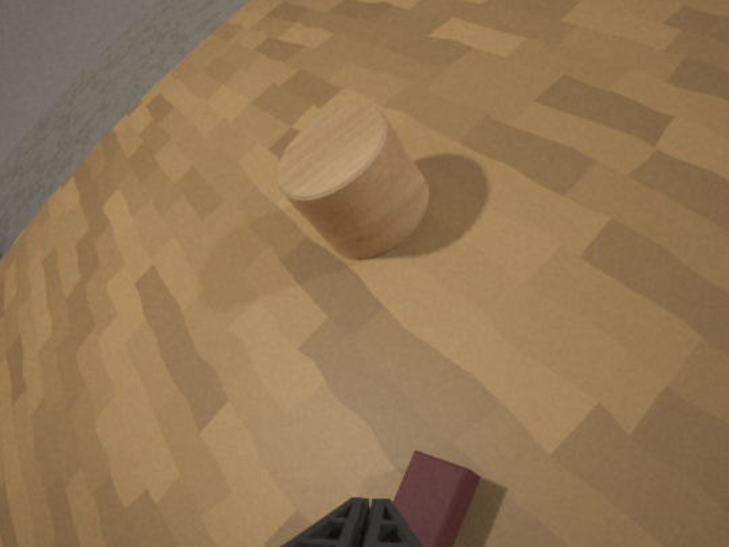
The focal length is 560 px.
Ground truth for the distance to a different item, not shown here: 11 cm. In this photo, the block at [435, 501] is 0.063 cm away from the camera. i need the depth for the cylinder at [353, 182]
About 21.7 cm.
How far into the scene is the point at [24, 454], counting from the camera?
About 31.7 cm.
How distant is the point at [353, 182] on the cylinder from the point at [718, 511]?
About 17.4 cm.
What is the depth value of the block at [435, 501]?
I think there's been a mix-up: it looks like 16.3 cm, not 0.063 cm.
